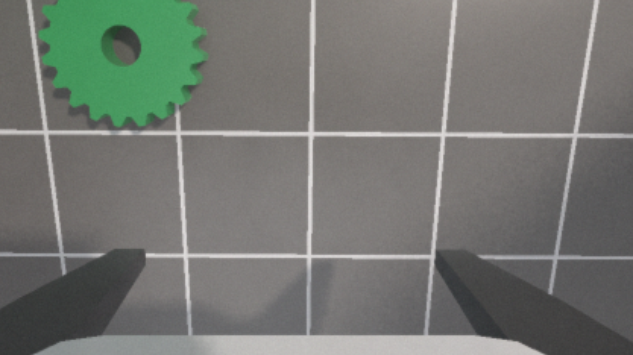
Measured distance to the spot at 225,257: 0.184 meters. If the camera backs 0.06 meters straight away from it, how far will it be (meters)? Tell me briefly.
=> That would be 0.244 meters.
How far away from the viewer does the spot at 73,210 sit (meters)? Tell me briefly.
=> The depth is 0.177 meters.
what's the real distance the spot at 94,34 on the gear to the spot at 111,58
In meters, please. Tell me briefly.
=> 0.009 meters
